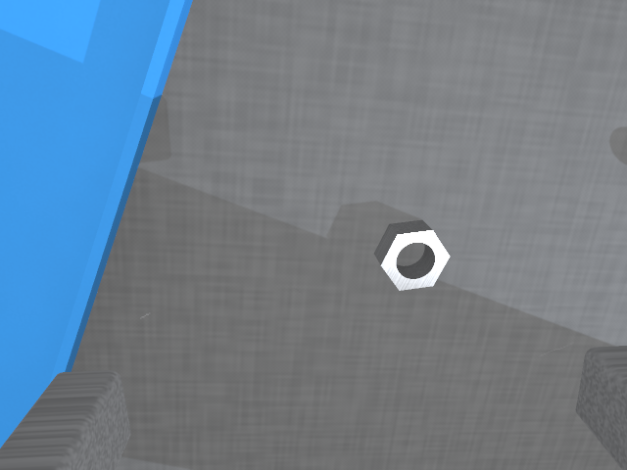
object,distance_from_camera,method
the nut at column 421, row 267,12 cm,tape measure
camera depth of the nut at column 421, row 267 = 12 cm
